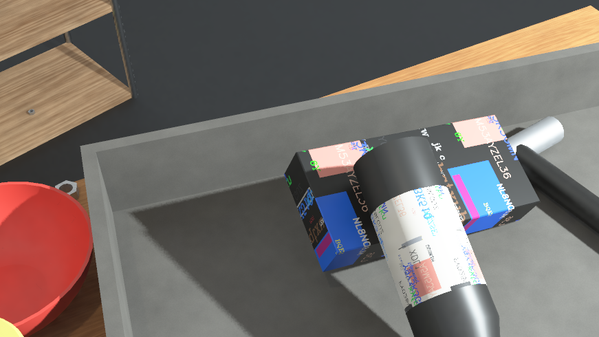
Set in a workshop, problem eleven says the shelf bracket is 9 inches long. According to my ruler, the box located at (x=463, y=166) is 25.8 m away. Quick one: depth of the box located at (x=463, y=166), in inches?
25.8 m can't be right. It looks like about 25.8 inches.
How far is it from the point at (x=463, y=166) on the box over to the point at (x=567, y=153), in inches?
~6.1 inches
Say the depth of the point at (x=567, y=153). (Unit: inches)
~29.7 inches
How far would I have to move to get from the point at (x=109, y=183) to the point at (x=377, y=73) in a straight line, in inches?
~49.6 inches
